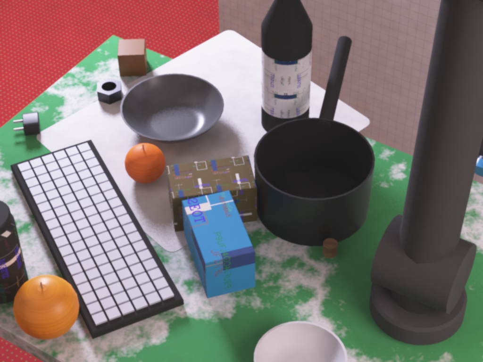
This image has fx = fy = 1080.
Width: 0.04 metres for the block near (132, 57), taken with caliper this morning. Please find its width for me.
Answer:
0.04 metres
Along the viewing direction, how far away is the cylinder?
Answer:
~1.26 metres
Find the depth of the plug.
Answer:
~1.42 metres
